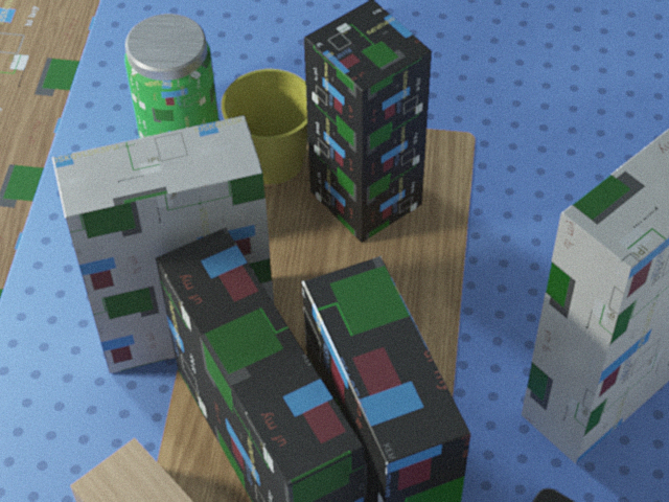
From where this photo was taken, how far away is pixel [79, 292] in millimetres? 1233 millimeters, roughly.
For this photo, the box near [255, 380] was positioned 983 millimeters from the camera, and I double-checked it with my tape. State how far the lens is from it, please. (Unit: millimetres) 983 millimeters from the camera.
